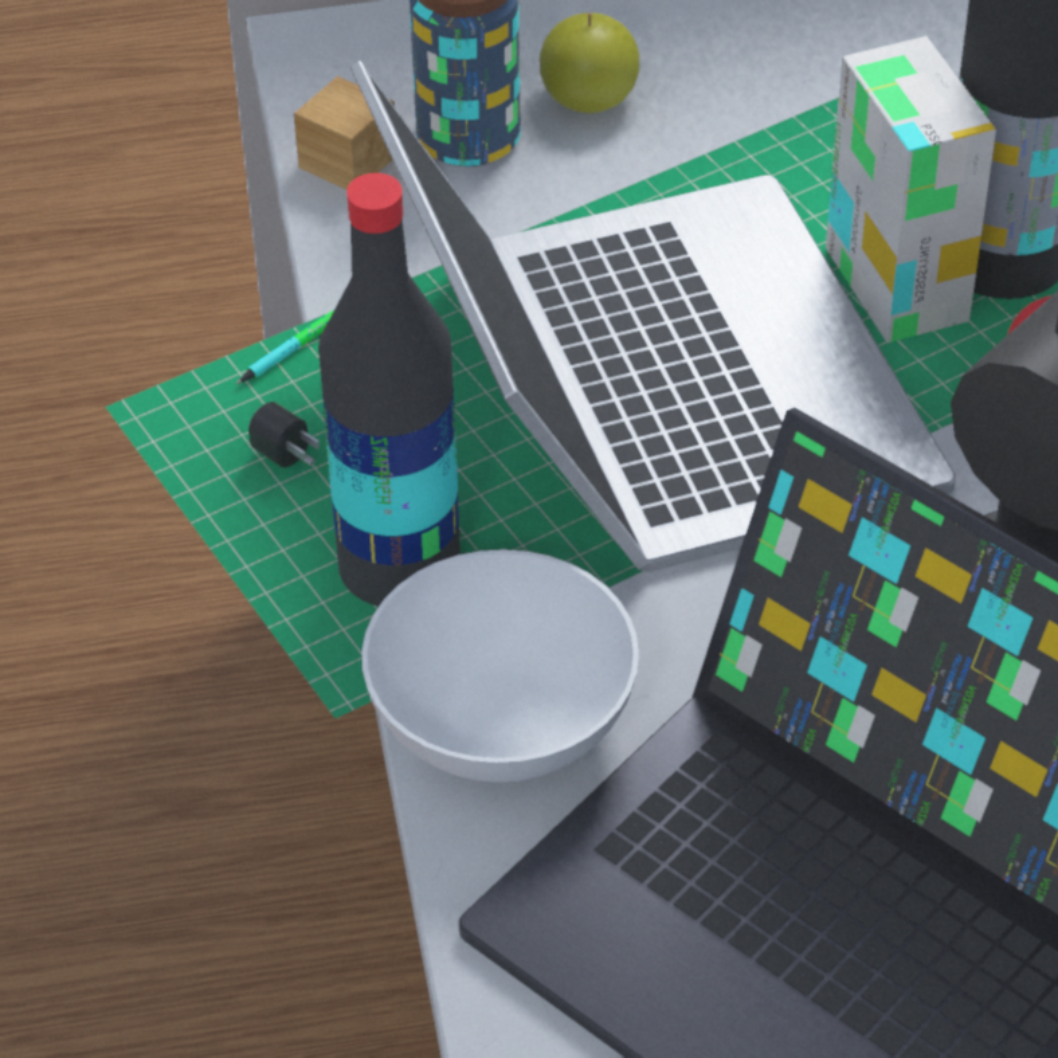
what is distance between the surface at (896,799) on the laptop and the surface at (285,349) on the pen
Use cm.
53 centimeters
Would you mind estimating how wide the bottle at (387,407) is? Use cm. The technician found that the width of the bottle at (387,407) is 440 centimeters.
Roughly 7 centimeters. The 440 centimeters figure must have the wrong number or unit.
